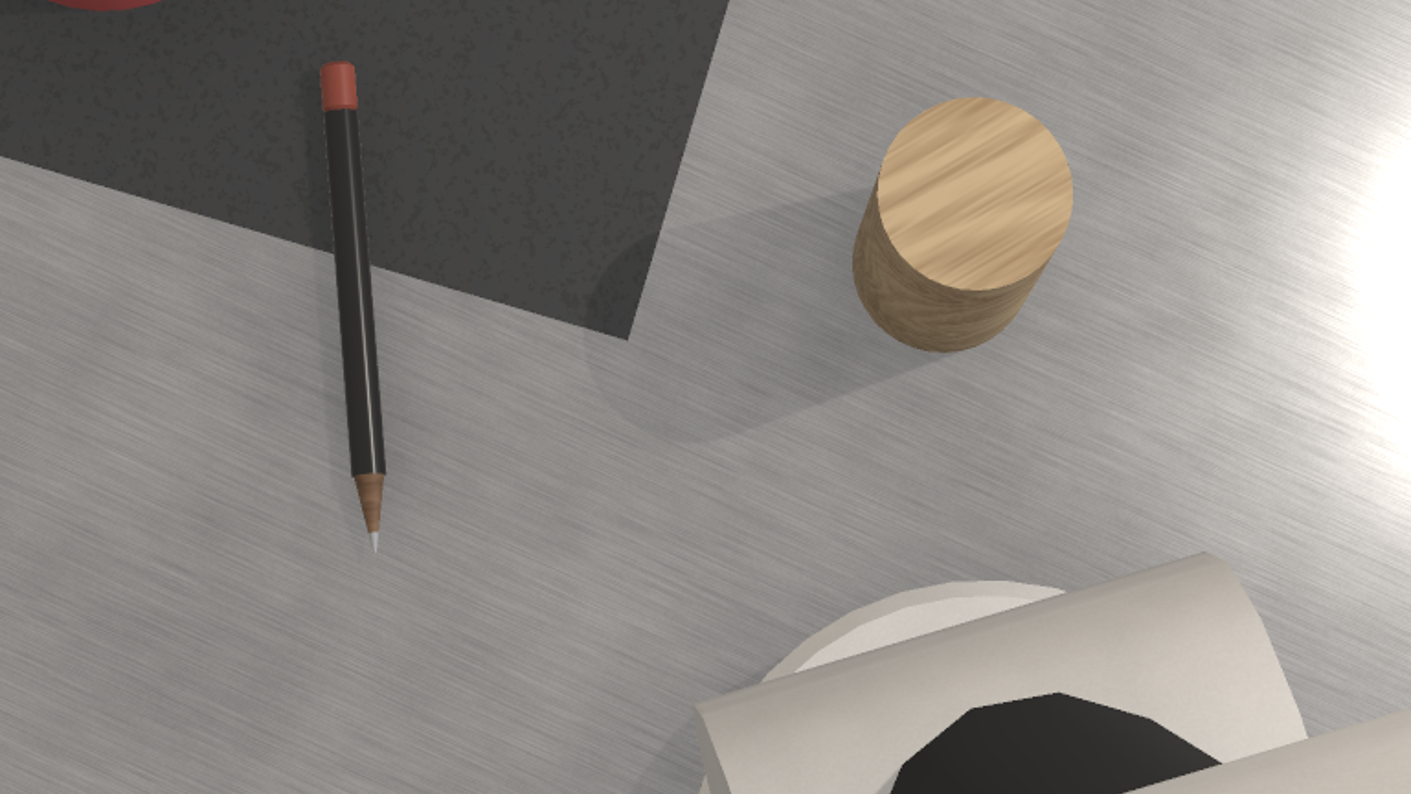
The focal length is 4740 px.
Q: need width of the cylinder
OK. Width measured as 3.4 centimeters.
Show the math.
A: Real size = 3.4 cm (given)
So the width is 3.4 cm.
